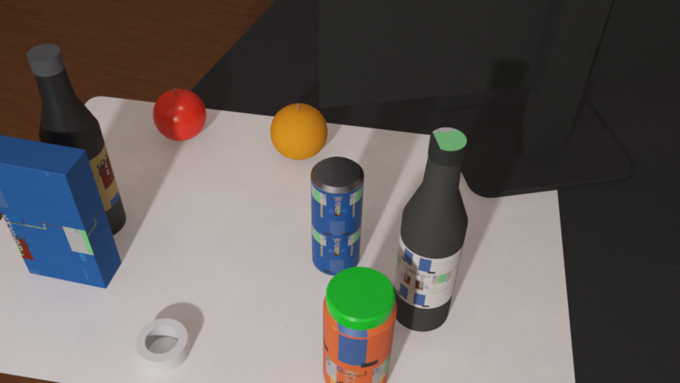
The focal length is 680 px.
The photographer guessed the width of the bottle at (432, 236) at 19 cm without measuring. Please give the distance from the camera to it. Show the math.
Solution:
Physical span ≈ 5.7 cm
Endpoints: (401, 223), (464, 235)
Span in the image = √((464 − 401)² + (235 − 223)²) = 64 px
Depth = focal length × physical span / span in the image = 680 × 5.7 / 64 = 60.6 cm
